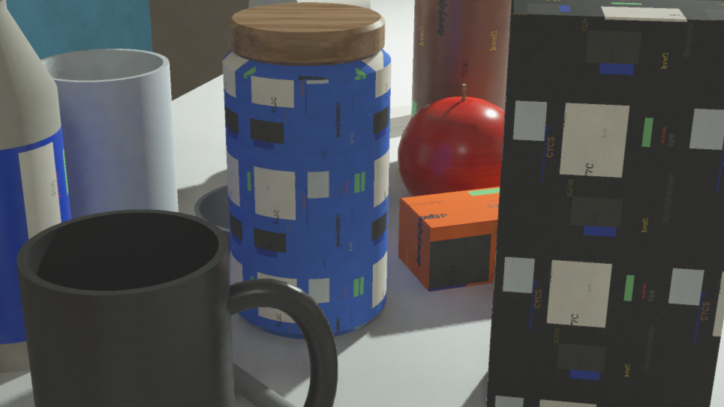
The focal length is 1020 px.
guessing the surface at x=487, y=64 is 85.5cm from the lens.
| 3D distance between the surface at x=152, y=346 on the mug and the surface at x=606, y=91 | 18.8cm |
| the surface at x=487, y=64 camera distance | 67.5cm |
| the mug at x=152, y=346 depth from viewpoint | 31cm |
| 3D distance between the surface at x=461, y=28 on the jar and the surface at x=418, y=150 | 10.1cm |
